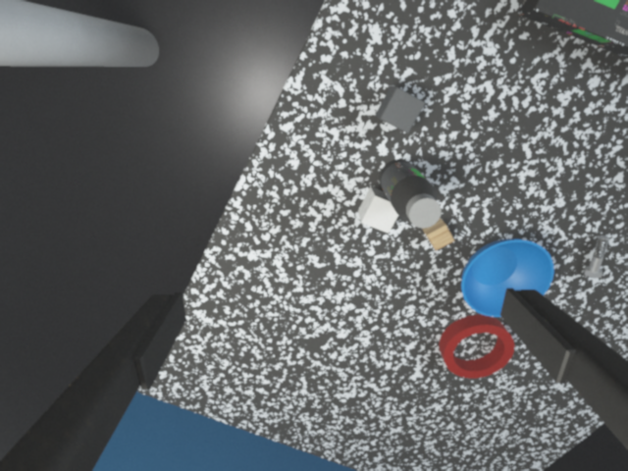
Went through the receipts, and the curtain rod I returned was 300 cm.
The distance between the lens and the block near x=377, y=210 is 42.9 cm.
